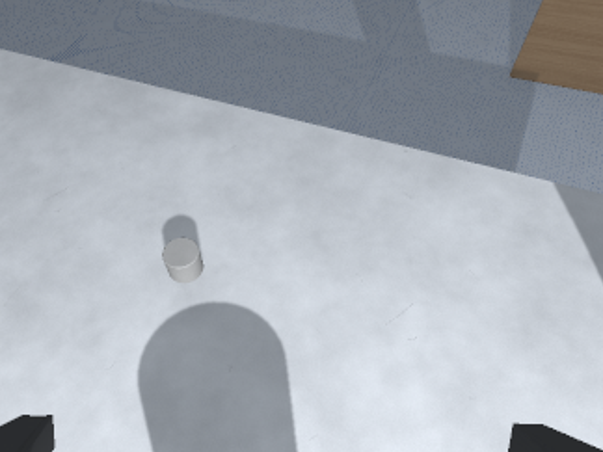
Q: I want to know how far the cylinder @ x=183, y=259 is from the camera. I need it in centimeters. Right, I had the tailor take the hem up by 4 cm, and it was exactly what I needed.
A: ~35 cm
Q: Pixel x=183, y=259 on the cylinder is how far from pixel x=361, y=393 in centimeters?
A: ~16 cm
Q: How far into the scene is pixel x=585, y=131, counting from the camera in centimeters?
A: ~152 cm
